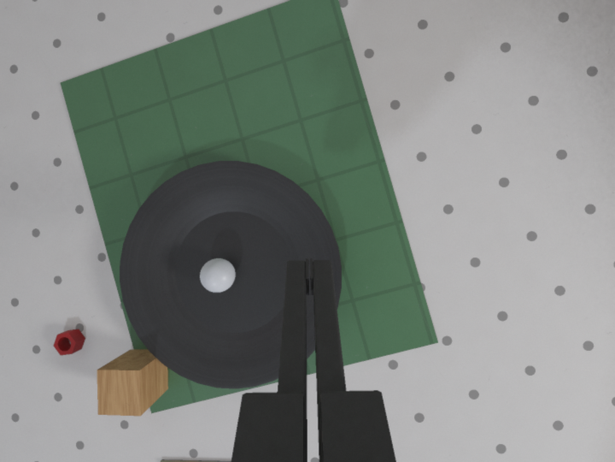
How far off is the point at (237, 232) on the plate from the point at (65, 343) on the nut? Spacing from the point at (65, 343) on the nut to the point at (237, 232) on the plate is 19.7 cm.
19.7 cm
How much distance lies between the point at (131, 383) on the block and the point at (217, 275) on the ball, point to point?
10.9 cm
